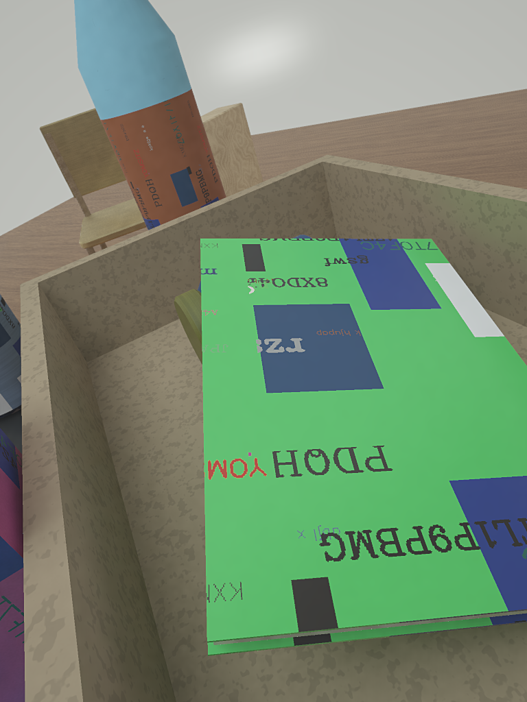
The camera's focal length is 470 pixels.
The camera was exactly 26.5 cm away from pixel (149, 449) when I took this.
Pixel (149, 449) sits 26.5 cm from the camera.
